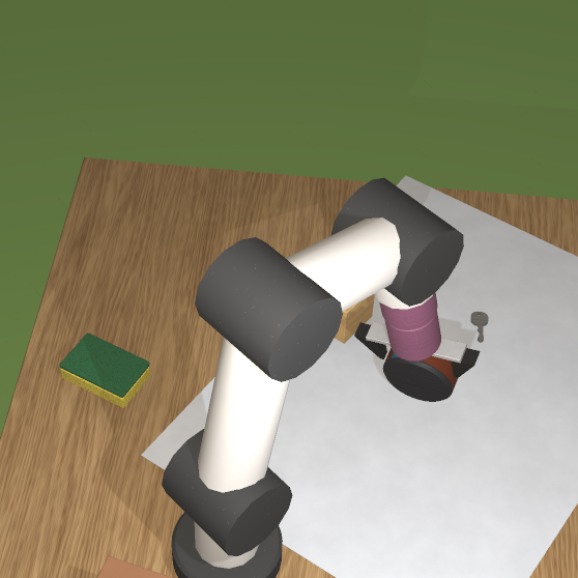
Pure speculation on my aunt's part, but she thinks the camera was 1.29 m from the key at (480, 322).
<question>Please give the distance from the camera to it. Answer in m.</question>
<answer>1.69 m</answer>
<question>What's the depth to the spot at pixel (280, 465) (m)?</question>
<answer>1.54 m</answer>
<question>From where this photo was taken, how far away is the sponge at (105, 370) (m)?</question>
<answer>1.59 m</answer>
